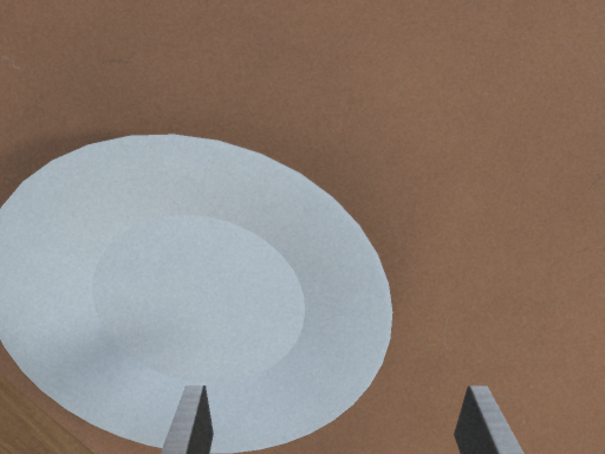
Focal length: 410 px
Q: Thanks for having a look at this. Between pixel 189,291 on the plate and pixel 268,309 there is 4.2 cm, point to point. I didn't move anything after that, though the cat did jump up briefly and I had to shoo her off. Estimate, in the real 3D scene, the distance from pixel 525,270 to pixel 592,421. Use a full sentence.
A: Between pixel 525,270 and pixel 592,421, the distance is 13.7 cm.
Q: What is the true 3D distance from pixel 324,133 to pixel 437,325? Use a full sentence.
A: The Euclidean distance from pixel 324,133 to pixel 437,325 measures 12.6 cm.
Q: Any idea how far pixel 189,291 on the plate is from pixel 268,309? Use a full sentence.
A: Pixel 189,291 on the plate and pixel 268,309 are 4.2 cm apart.
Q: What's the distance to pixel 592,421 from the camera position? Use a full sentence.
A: Seen from the camera, pixel 592,421 lies at a depth of 26.6 cm.
